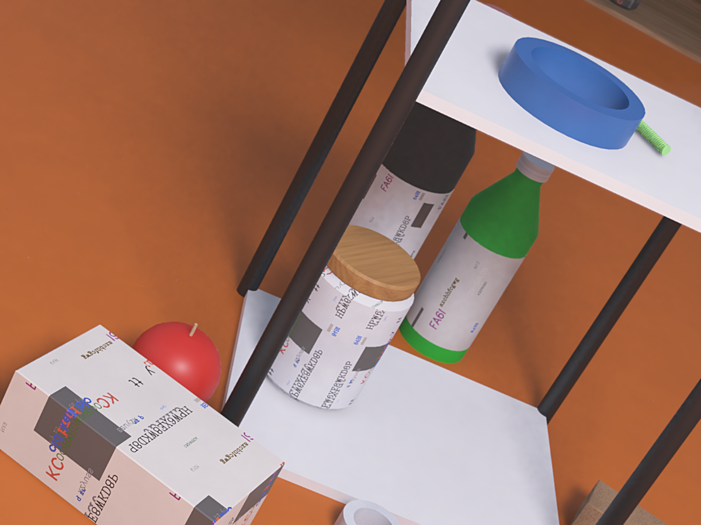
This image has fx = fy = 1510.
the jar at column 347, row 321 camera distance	113 cm
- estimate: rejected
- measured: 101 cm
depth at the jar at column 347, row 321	101 cm
